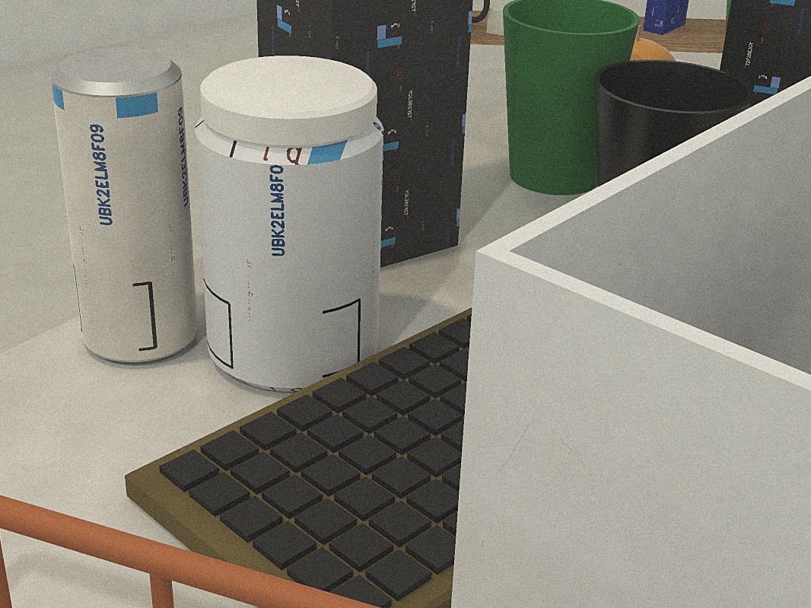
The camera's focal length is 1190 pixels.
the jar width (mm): 76
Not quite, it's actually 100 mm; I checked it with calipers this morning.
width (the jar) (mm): 100
